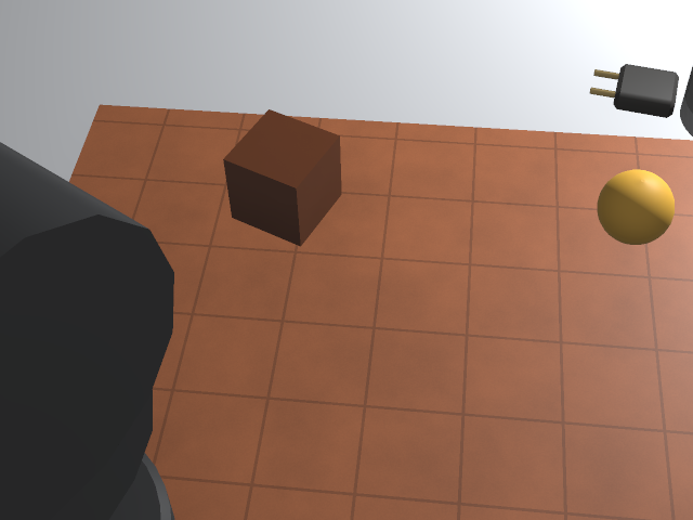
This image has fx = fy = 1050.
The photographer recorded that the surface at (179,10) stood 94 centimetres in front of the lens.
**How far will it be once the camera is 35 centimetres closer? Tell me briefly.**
That would be 59 centimetres.

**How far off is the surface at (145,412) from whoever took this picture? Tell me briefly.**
48 centimetres from the camera.

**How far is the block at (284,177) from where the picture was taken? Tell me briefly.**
Depth: 71 centimetres.

